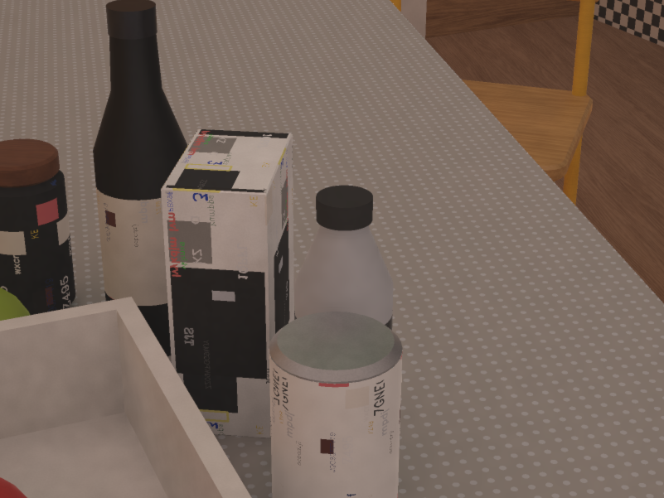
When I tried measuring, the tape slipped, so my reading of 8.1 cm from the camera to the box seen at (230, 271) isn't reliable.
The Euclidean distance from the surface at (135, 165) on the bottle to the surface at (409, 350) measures 22.3 cm.
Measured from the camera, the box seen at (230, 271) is 72.3 cm away.
